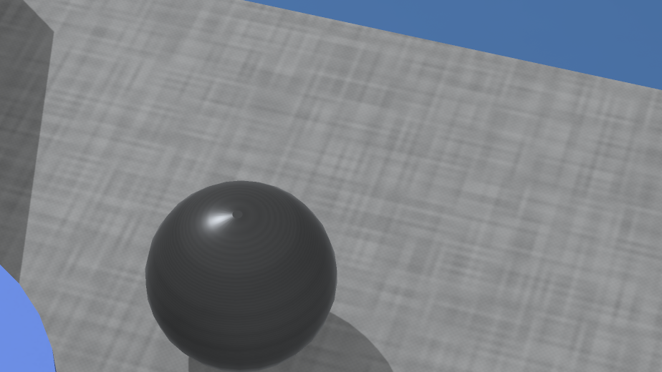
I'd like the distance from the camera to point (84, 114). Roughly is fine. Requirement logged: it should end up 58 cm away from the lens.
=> 47 cm
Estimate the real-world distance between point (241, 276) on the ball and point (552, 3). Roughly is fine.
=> 107 cm
